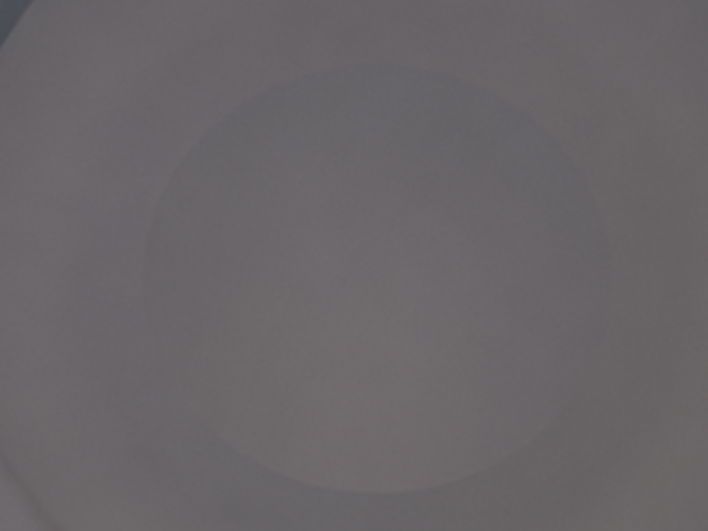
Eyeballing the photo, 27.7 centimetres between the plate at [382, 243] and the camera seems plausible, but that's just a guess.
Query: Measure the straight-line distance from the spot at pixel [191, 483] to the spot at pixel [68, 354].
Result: Estimated: 5.6 centimetres.
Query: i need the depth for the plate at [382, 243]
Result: The plate at [382, 243] sits about 22.3 centimetres away.
